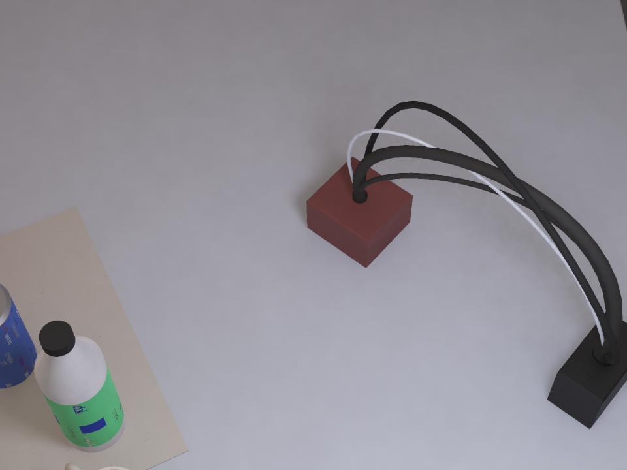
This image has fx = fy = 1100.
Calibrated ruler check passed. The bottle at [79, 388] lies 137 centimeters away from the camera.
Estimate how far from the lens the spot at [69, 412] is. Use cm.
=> around 141 centimeters
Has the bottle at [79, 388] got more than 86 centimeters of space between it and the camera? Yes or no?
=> yes
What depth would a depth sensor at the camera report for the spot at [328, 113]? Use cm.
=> around 186 centimeters
